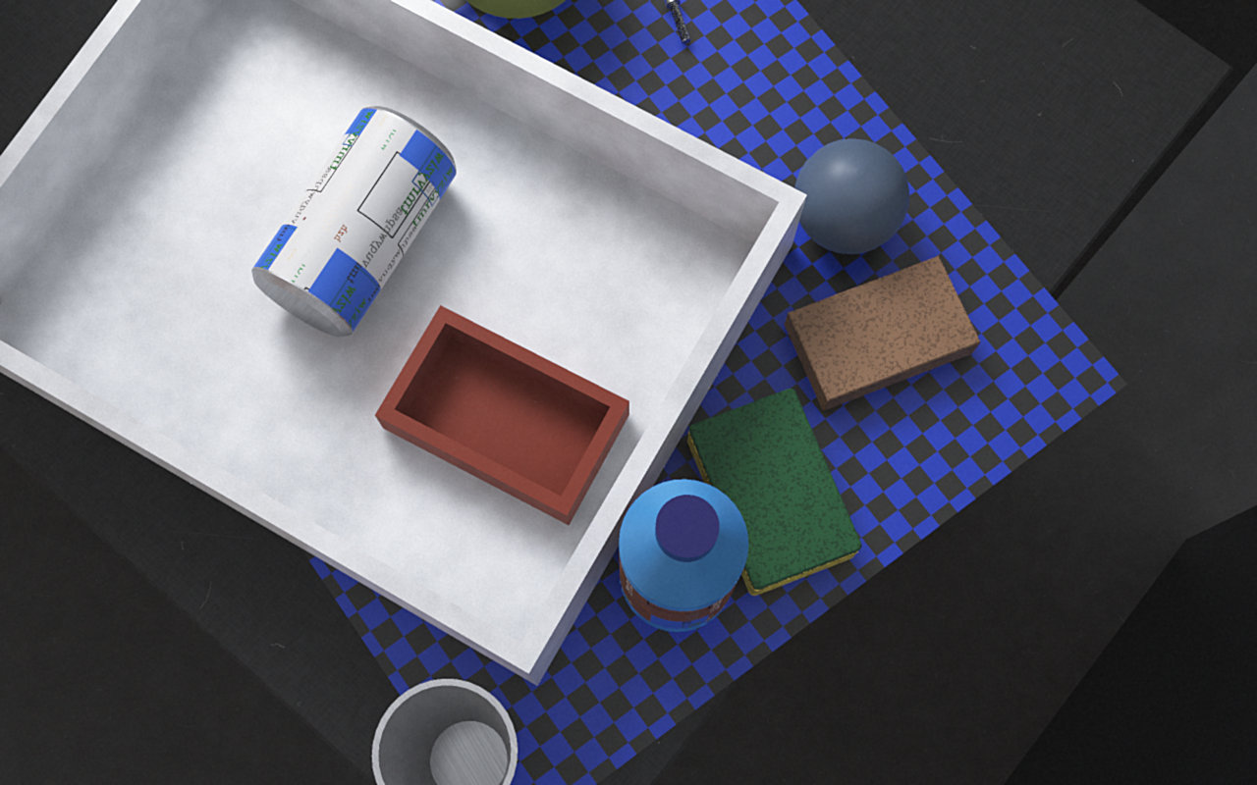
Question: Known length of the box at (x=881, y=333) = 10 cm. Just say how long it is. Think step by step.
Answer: Real span ~ 10.0 cm, as given
Answer: 10.0 cm
